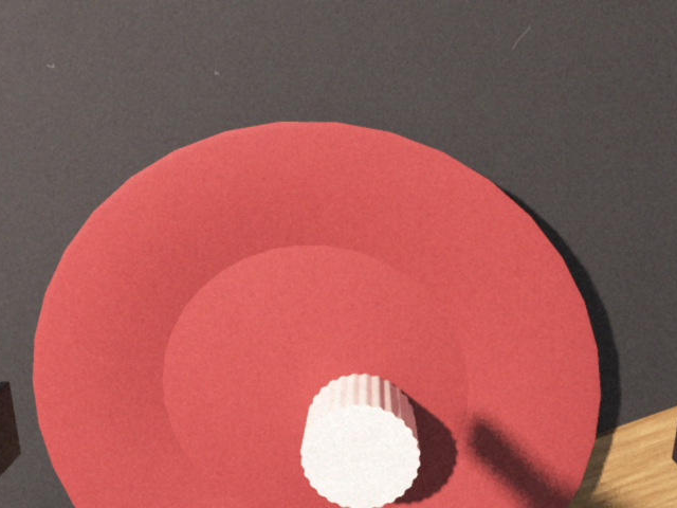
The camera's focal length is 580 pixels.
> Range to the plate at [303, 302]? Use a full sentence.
The depth of the plate at [303, 302] is 23.8 cm.
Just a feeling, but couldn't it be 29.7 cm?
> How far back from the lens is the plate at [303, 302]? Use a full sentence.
The camera depth at the plate at [303, 302] is 23.8 cm.
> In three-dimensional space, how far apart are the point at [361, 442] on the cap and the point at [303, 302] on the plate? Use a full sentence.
Measured in 3D, the distance from the point at [361, 442] on the cap to the point at [303, 302] on the plate is 6 cm.
